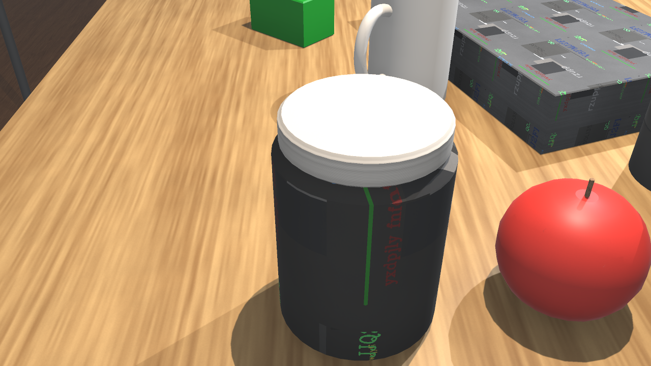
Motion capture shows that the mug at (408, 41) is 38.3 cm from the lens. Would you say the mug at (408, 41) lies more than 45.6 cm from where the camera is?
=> no
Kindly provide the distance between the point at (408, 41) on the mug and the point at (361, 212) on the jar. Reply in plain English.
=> It comes to 21.8 cm.
